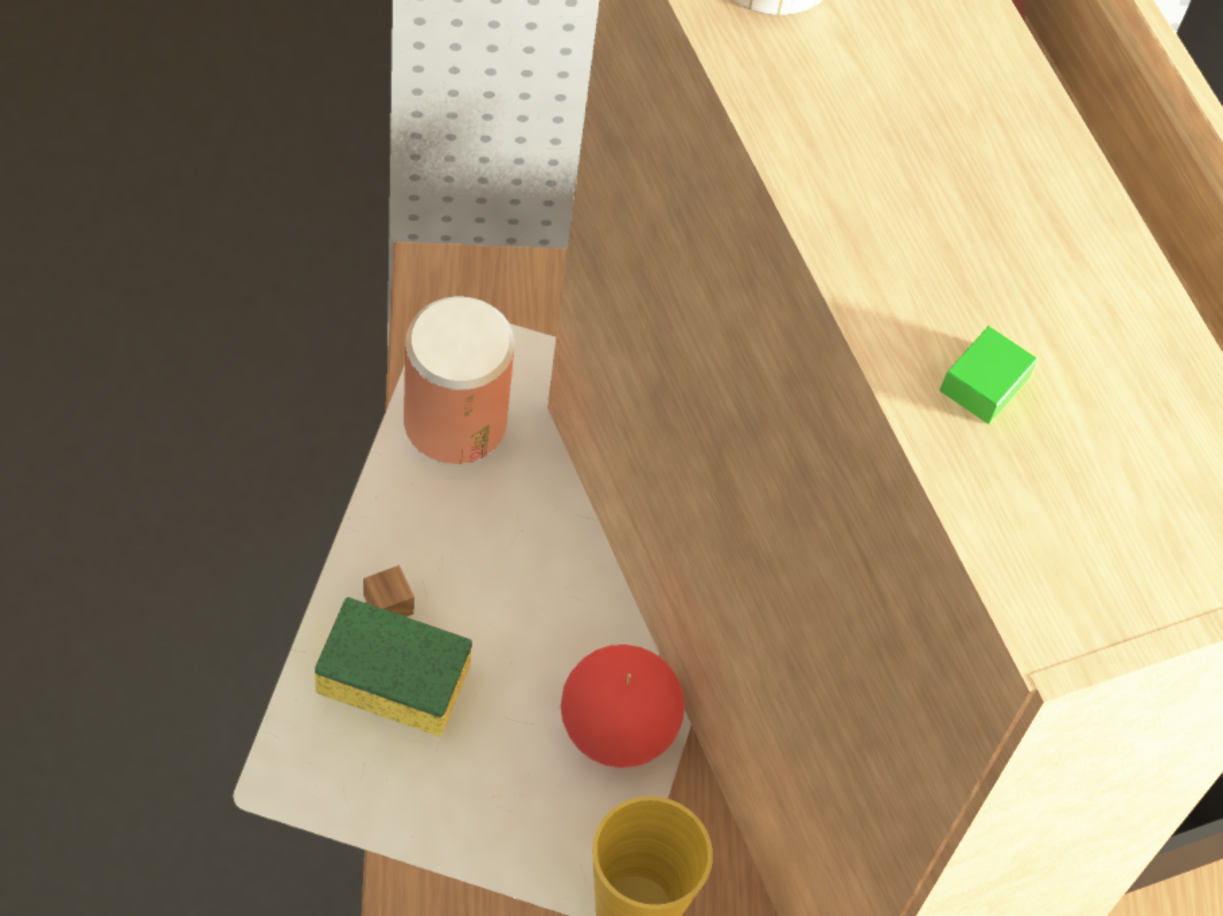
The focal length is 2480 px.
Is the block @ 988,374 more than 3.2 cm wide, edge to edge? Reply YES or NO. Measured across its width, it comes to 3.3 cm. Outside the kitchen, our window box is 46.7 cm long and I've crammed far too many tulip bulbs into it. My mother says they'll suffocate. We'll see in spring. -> YES
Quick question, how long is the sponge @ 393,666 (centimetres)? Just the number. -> 10.4
